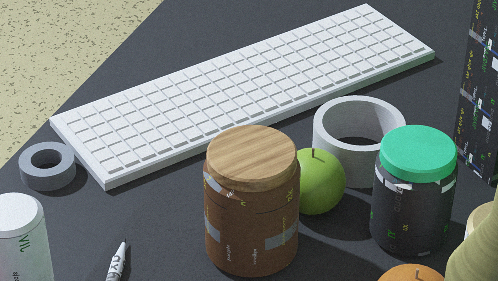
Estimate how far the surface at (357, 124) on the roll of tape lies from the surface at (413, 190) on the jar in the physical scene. Straight-line distance, the surface at (413, 190) on the jar to the surface at (357, 124) on the roll of tape: 0.202m.
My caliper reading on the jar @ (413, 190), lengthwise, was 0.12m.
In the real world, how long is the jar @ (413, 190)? The overall length of the jar @ (413, 190) works out to 0.12m.
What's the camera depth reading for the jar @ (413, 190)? The distance from the camera to the jar @ (413, 190) is 0.916m.
